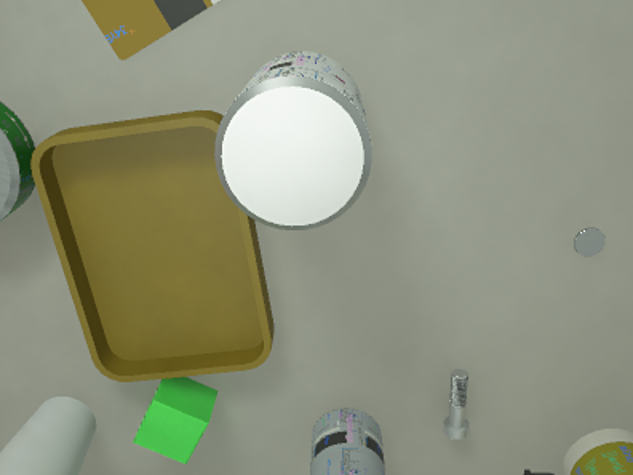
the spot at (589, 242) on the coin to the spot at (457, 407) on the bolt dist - 5.8 in
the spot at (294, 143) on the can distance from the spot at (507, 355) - 10.1 in
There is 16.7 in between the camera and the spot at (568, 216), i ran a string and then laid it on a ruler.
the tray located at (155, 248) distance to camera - 17.2 in
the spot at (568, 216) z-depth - 16.7 in
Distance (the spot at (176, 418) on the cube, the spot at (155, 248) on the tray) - 4.6 in
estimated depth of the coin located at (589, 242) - 16.9 in
